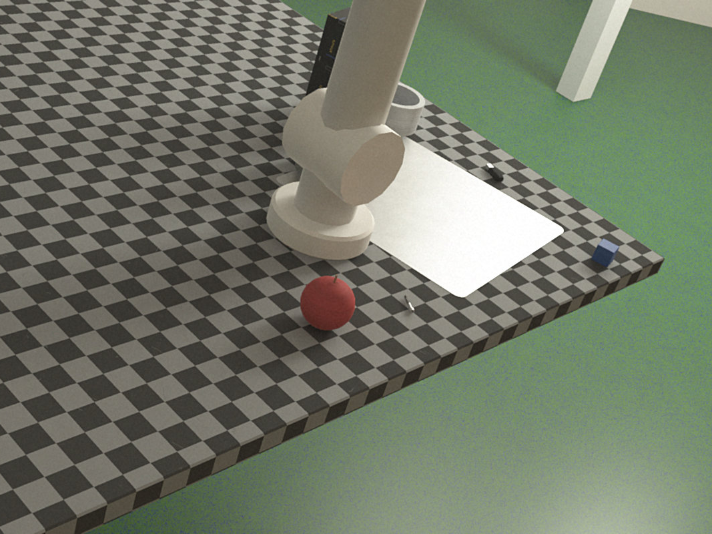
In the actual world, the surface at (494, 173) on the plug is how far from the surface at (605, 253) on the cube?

0.23 metres

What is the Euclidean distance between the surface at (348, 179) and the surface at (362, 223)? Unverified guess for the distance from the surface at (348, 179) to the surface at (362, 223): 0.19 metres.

0.11 metres

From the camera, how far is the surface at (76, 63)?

1.61 metres

